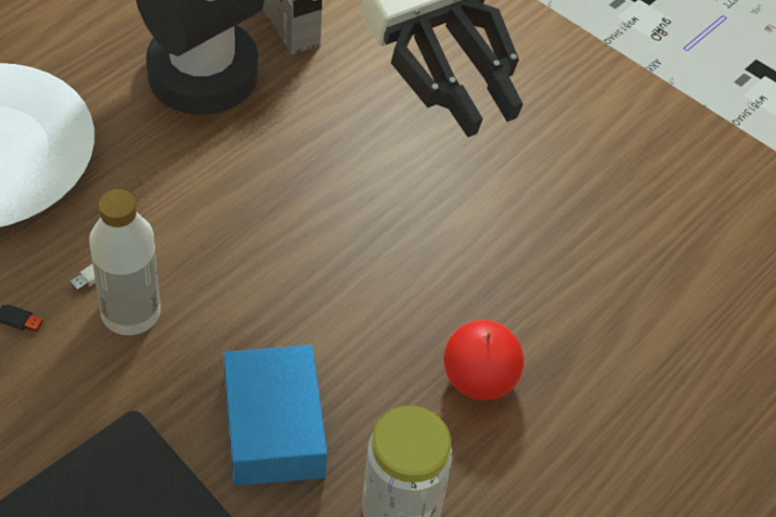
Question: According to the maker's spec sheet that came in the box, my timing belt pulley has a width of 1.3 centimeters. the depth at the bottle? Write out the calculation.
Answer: Real size: about 5.3 cm
Edge pixels: (92, 266), (155, 257)
Size in pixels = sqrt((155 - 92)^2 + (266 - 257)^2) = 64 px
Focal length: about 1400 px
Distance from the camera = focal length * real size / size in pixels = 1400 * 5.3 / 64 = 115.9 cm
